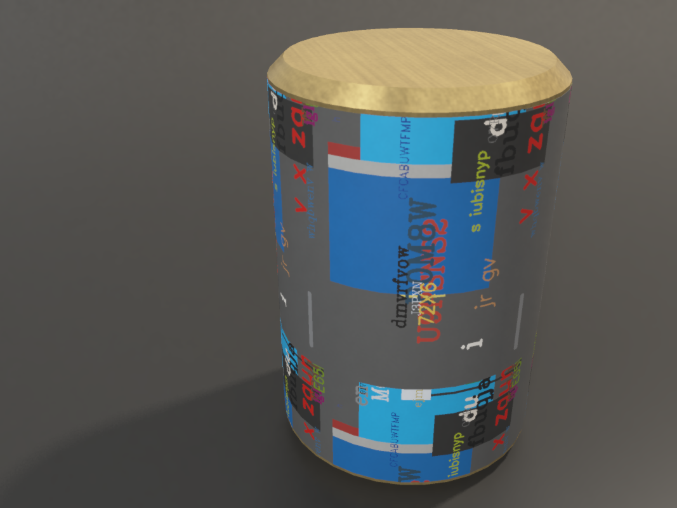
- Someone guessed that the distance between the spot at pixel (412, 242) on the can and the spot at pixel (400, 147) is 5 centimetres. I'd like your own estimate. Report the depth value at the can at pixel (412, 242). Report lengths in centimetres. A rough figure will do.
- Approx. 16 centimetres.
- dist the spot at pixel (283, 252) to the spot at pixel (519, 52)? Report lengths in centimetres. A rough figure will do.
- Approx. 8 centimetres.
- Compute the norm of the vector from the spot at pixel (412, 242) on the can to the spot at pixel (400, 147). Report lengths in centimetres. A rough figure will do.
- Approx. 2 centimetres.
